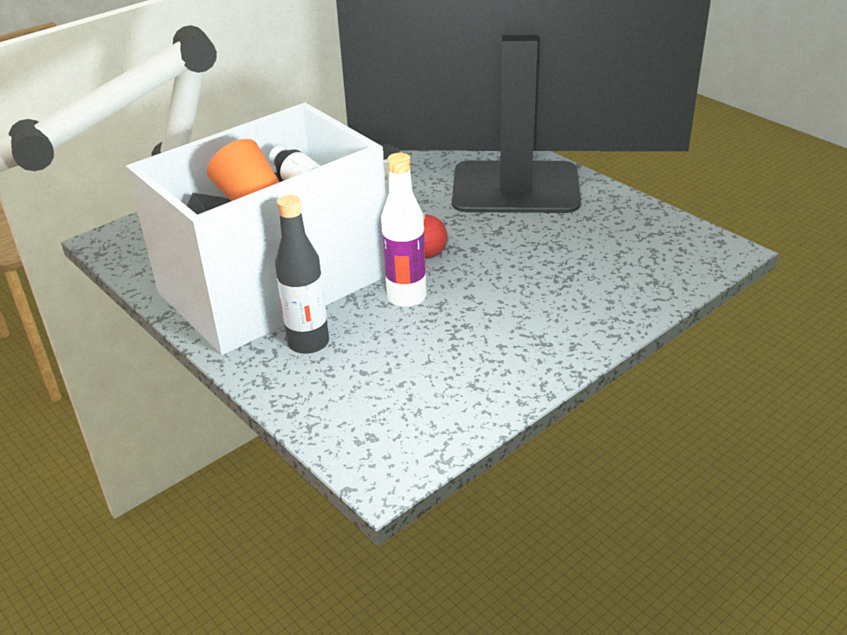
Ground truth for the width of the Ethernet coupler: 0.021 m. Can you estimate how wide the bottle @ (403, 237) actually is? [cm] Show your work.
Depth: about 135.3 cm
Edges: (382, 230), (422, 228)
Apparent span = sqrt((422 - 382)^2 + (230 - 228)^2) = 40 px
Focal length: about 950 px
Real span = depth * apparent span / focal length = 135.3 * 40 / 950 = 5.7 cm
